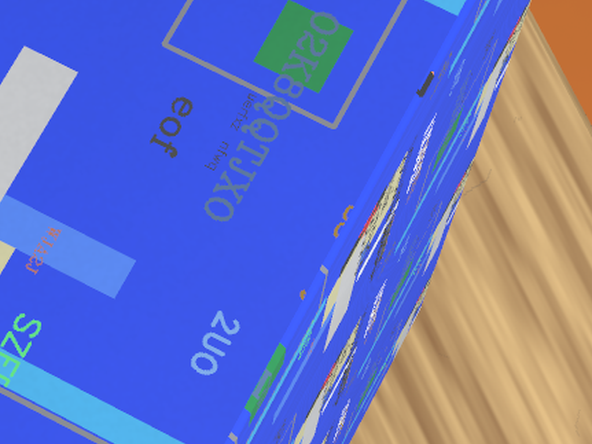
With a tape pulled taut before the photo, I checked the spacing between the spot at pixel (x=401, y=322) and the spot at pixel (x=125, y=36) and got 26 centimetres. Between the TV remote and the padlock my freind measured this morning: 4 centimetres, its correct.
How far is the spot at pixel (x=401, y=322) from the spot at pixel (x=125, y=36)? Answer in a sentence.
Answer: From the spot at pixel (x=401, y=322) to the spot at pixel (x=125, y=36) it is 26 centimetres.
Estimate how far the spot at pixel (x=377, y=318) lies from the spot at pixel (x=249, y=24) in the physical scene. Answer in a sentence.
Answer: Measured in 3D, the distance from the spot at pixel (x=249, y=24) to the spot at pixel (x=377, y=318) is 15.4 centimetres.
